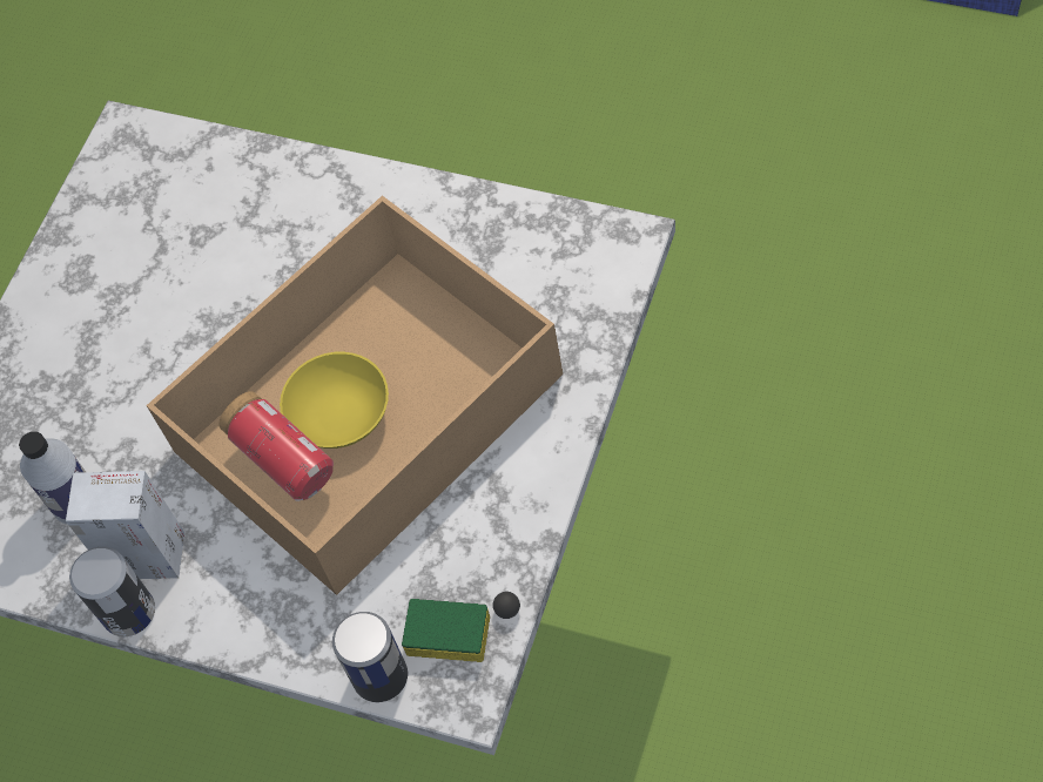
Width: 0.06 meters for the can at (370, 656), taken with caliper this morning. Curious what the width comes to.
0.06 meters

